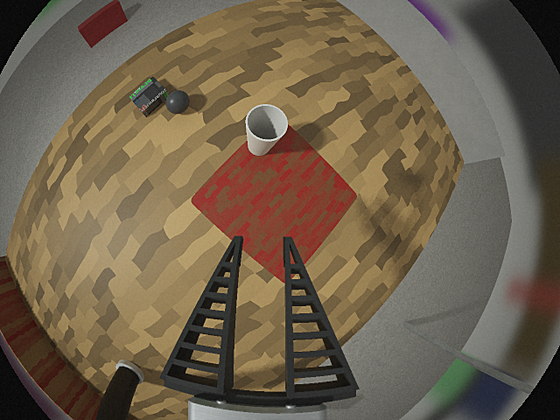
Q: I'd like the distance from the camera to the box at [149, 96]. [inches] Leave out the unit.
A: 12.2
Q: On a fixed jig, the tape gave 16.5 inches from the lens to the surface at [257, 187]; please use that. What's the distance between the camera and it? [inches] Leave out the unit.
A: 16.5
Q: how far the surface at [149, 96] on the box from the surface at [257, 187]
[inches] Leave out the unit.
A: 14.1
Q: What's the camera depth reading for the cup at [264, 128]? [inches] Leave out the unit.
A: 15
